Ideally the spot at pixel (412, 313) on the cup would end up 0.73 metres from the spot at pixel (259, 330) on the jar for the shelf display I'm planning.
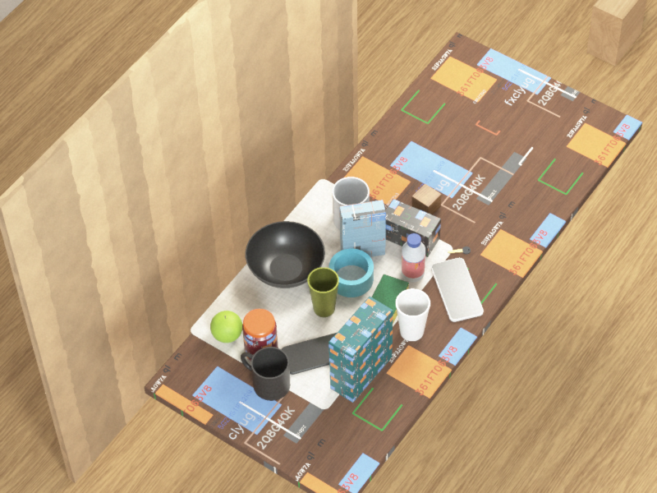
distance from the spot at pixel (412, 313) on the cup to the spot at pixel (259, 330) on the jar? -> About 0.35 metres.
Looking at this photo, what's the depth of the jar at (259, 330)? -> About 3.79 metres.
